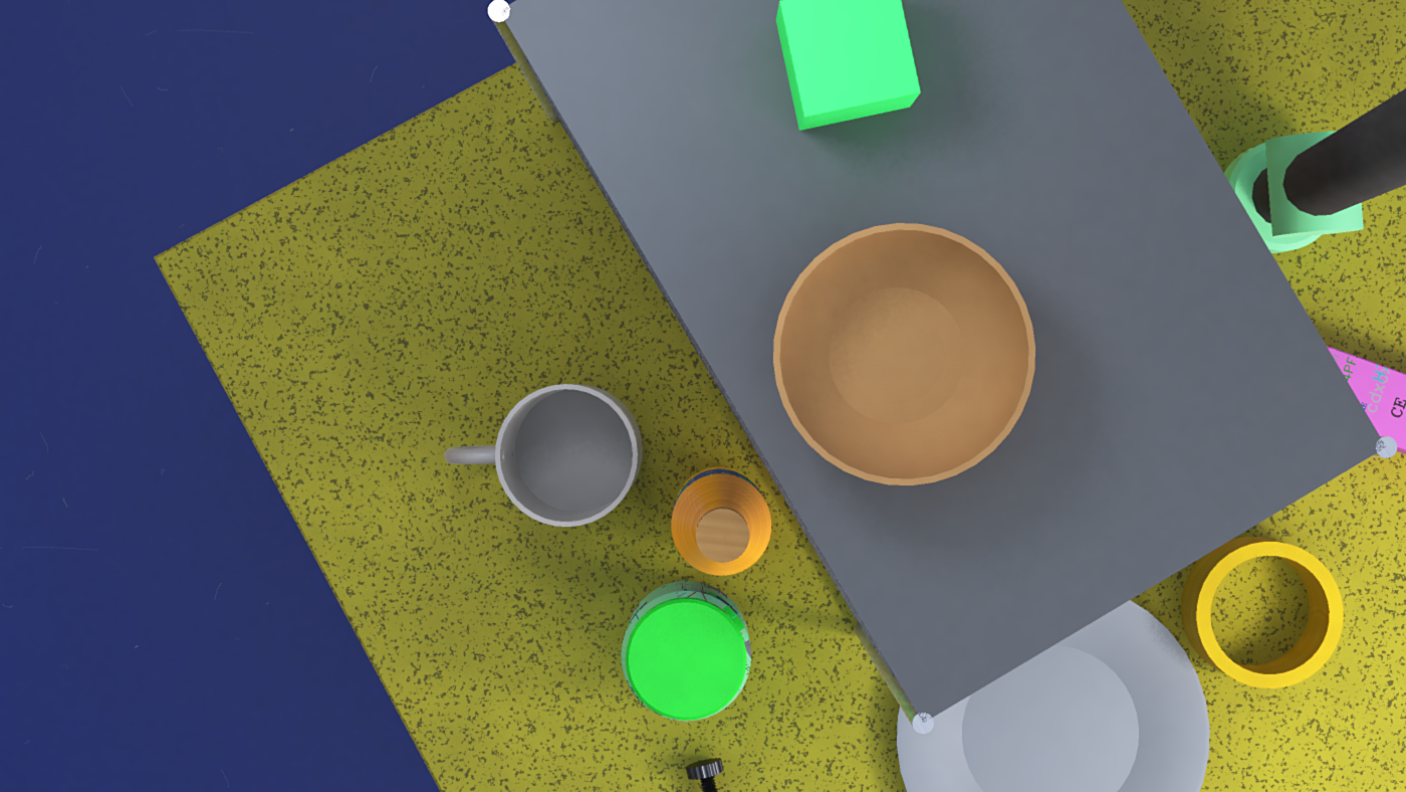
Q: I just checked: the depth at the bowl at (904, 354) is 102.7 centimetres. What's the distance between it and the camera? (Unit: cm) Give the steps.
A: Depth = 102.7 cm (your figure)
Answer: 102.7 cm
